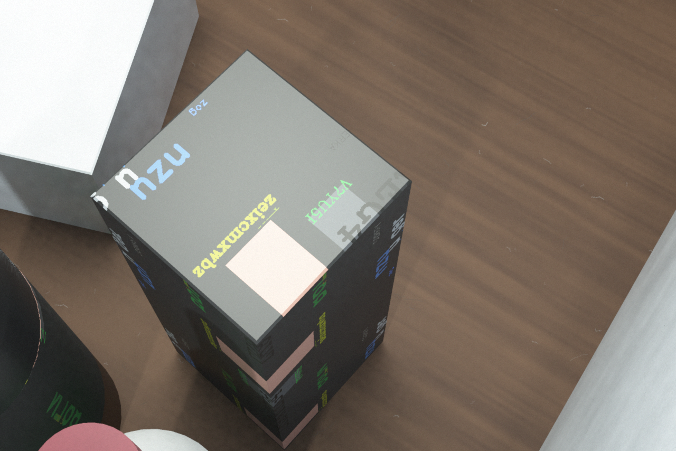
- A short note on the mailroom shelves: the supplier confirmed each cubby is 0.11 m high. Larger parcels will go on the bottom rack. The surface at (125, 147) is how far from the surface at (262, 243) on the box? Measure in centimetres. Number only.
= 20.1
